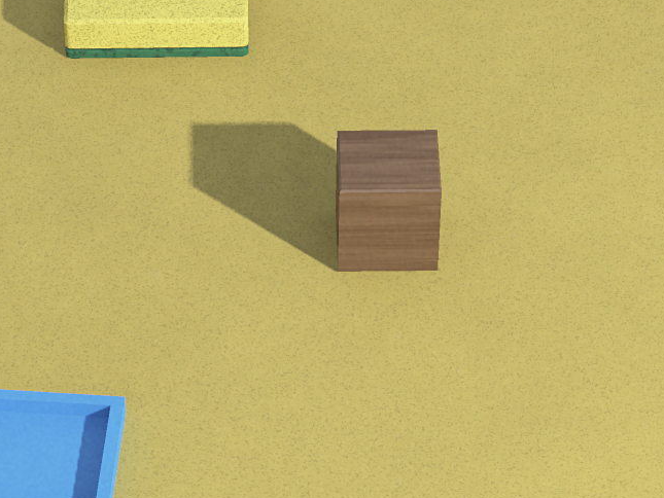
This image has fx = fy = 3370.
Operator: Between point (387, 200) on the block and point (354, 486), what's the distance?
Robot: 0.15 m
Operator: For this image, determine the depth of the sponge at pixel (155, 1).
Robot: 1.81 m
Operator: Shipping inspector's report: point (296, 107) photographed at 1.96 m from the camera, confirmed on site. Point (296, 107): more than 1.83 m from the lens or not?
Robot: Yes
